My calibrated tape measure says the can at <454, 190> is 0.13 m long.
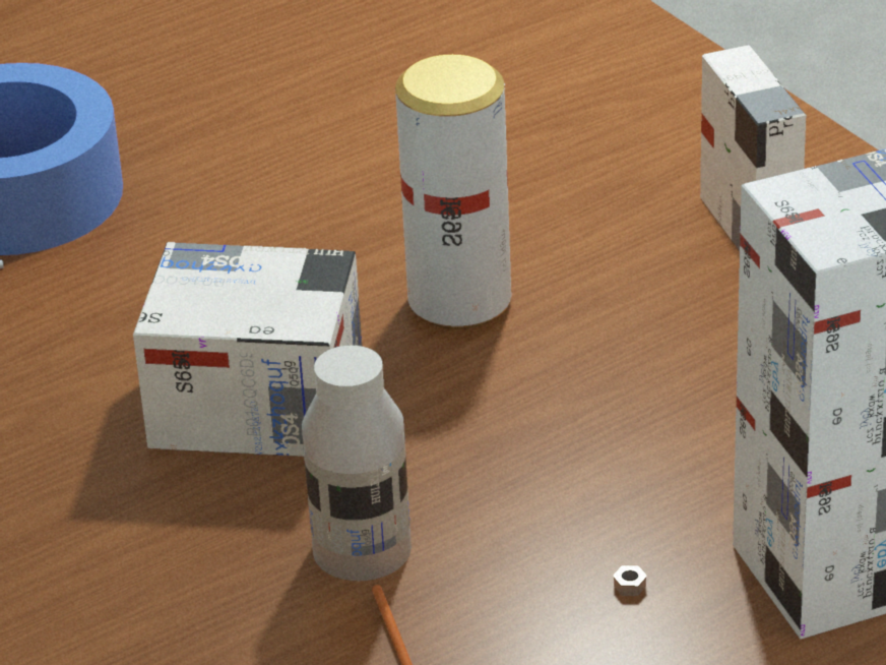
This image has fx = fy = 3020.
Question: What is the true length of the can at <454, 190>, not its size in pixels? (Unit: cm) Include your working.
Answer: True span = 13.0 cm (given)
There's nothing to calculate: the length is 13.0 cm.
